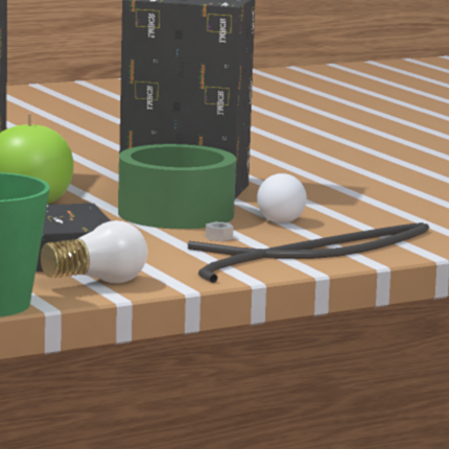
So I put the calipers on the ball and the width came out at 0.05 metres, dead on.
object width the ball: 0.05 metres
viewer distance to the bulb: 1.8 metres
